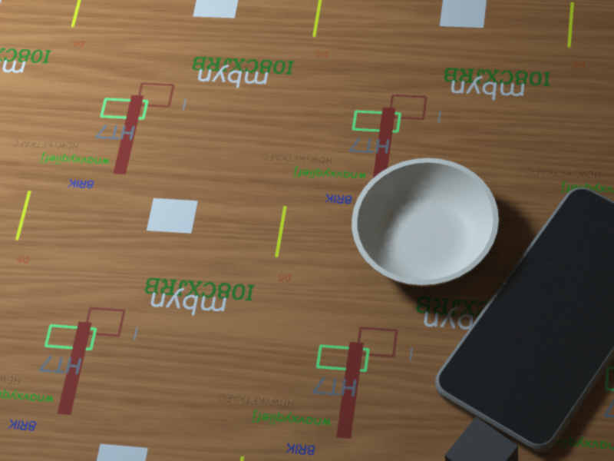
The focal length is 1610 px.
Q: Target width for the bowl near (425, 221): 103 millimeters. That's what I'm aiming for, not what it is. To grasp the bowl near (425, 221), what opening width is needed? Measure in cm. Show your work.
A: Depth ~ 89.4 cm
Edges: (352, 227), (497, 216)
Apparent size = sqrt((497 - 352)**2 + (227 - 216)**2) = 145 px
Physical size = depth * apparent size / focal length = 89.4 * 145 / 1610 = 8.1 cm
